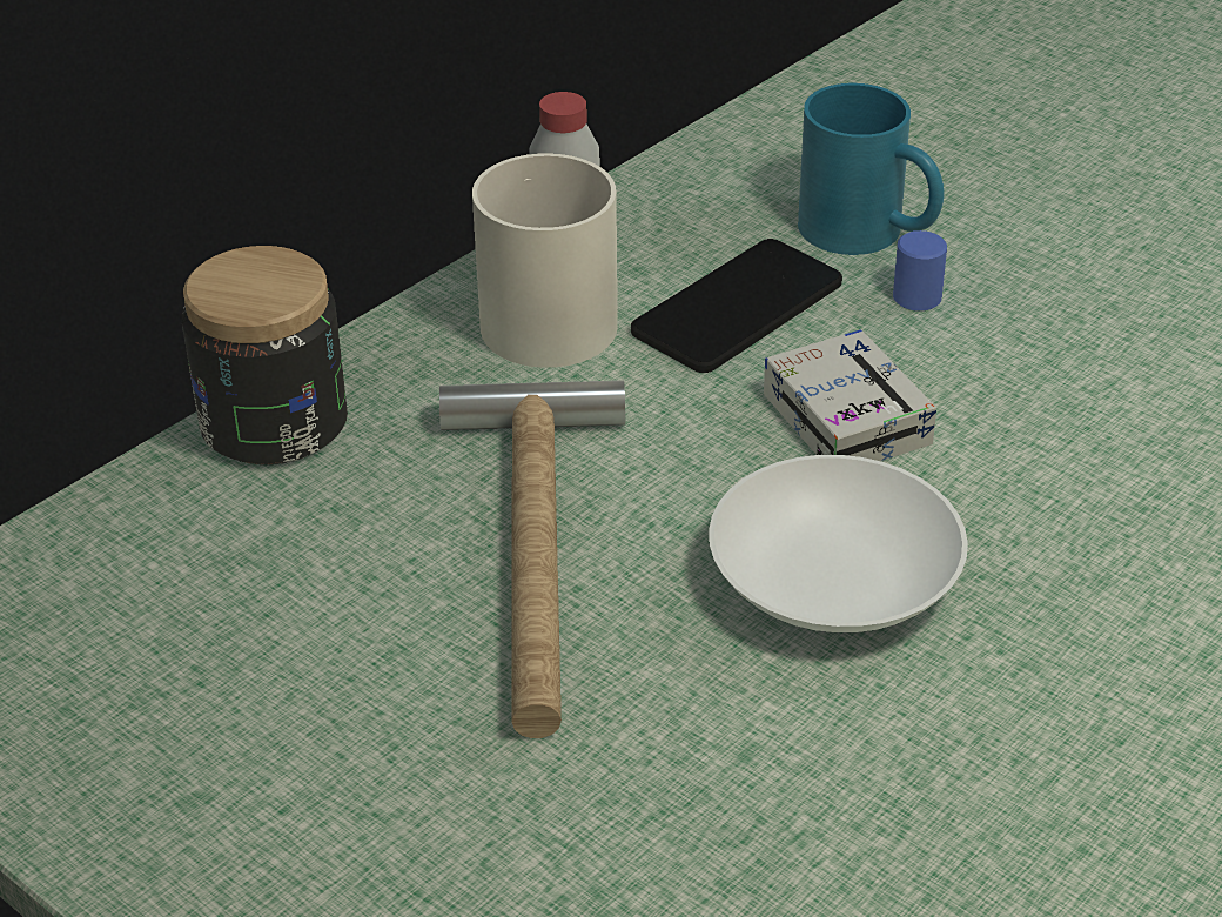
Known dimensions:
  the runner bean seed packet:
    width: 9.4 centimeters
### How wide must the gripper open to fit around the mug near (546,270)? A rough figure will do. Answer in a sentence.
It's about 9 centimeters across.

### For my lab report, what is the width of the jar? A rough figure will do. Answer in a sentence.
I'd say 8 centimeters.

